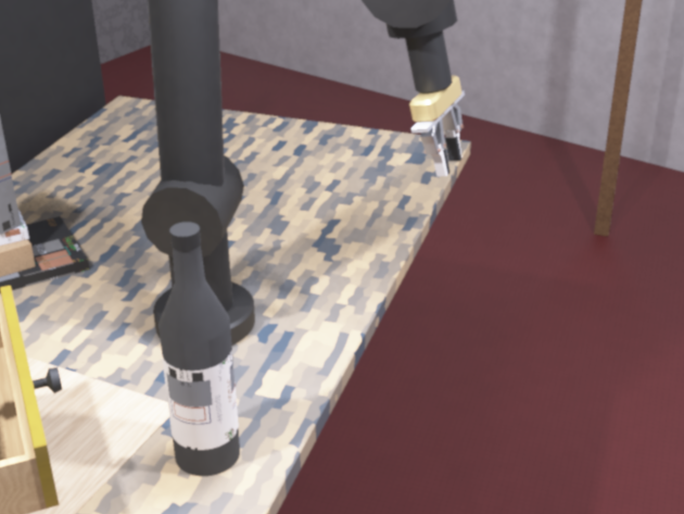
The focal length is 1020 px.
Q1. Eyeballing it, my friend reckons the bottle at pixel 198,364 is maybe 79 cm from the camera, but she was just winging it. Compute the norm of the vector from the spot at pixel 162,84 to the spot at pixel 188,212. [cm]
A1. 16.1 cm.

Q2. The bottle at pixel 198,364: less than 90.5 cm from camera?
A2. Nope.

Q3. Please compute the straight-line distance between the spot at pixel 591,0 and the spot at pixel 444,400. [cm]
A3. 181.5 cm.

